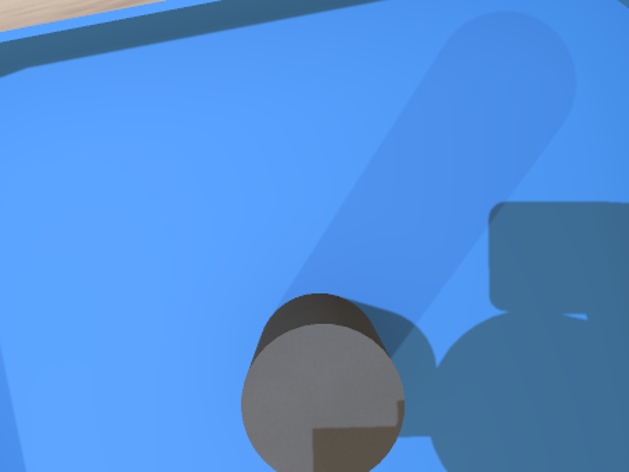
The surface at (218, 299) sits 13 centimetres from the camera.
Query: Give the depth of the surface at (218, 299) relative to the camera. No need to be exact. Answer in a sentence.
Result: The distance between the lens and the surface at (218, 299) is 13 centimetres.
